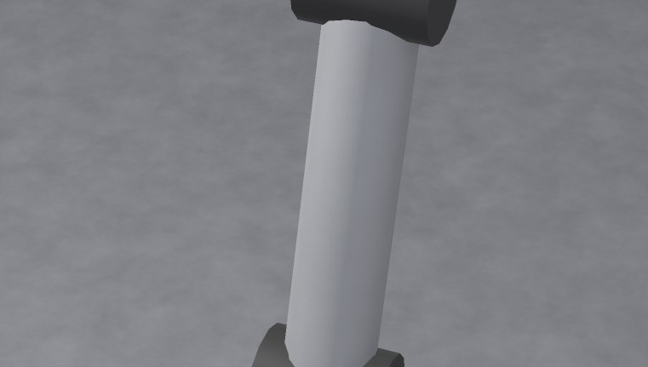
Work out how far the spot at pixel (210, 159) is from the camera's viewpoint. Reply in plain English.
Maybe 245.4 cm.
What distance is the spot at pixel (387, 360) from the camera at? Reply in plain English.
I'd say 85.7 cm.
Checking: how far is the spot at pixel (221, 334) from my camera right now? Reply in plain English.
About 217.3 cm.
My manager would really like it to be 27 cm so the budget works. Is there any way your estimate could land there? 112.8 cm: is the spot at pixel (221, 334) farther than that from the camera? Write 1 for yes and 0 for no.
1
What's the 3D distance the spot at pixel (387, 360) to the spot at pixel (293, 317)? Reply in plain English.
Around 4.9 cm, point to point.
